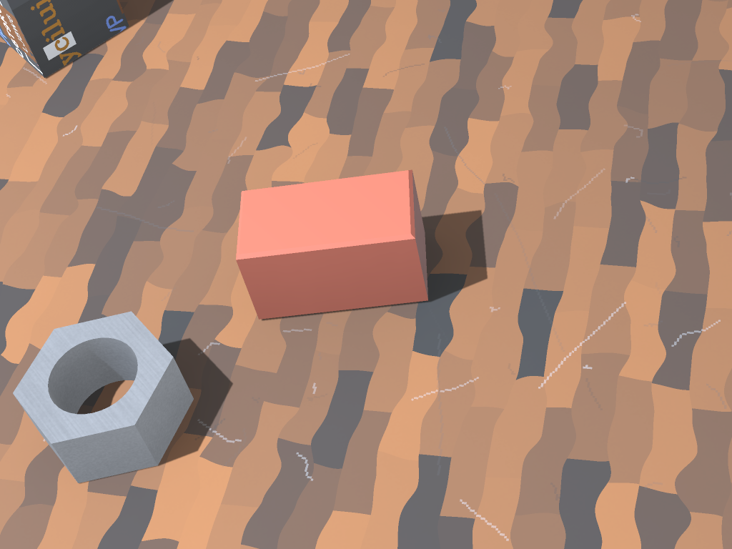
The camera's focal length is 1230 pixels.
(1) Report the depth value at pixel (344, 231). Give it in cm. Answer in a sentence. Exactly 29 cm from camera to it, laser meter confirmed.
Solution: I'll go with the given 29 centimeters.
